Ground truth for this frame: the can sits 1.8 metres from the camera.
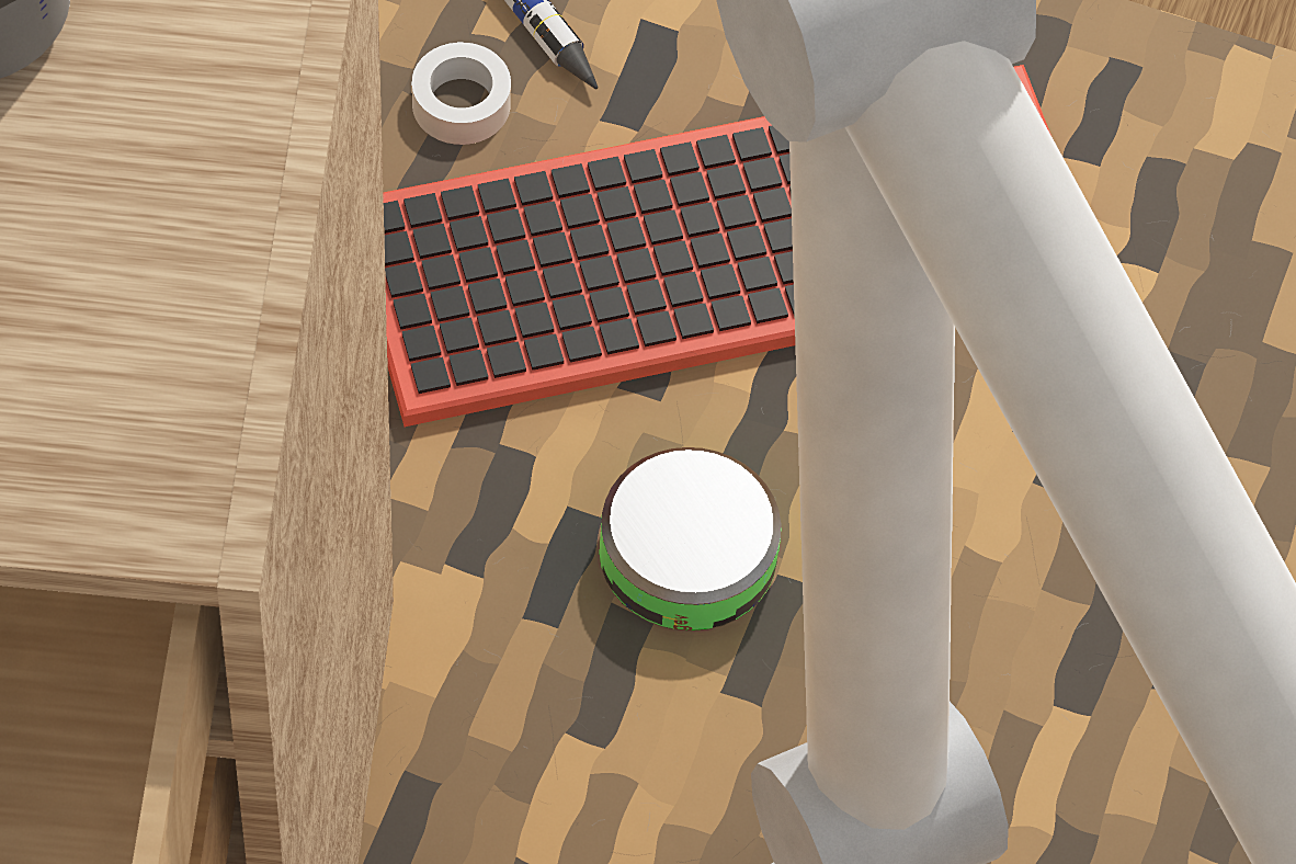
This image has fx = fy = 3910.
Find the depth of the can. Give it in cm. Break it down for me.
Depth ≈ 180.0 cm (given)
Answer: 180.0 cm
